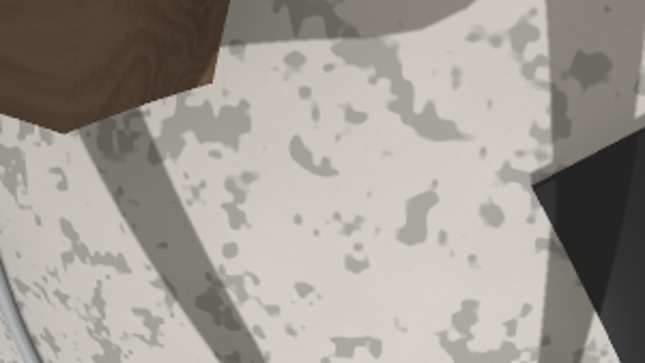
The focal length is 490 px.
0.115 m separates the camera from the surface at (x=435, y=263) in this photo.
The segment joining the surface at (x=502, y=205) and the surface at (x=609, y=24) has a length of 0.048 m.
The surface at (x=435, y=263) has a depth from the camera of 0.115 m.
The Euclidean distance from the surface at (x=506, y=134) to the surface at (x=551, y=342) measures 0.059 m.
